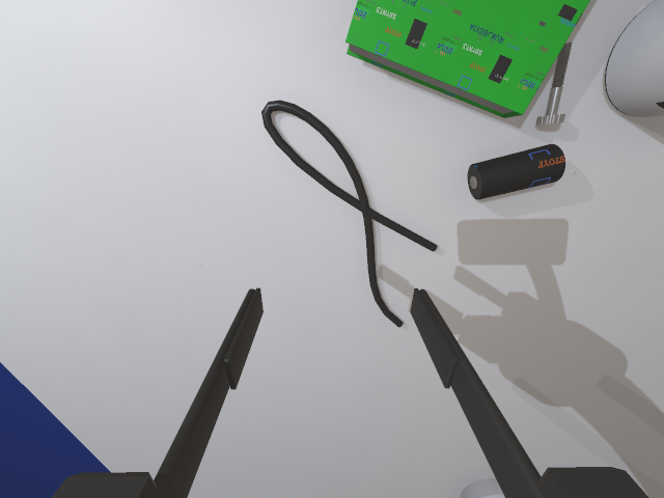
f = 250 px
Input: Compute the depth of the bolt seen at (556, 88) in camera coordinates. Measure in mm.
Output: roughly 160 millimetres
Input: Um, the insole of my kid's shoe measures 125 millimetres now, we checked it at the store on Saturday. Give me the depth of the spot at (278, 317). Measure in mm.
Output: roughly 262 millimetres
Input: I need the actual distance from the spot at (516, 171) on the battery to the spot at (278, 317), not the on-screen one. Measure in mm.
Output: roughly 236 millimetres
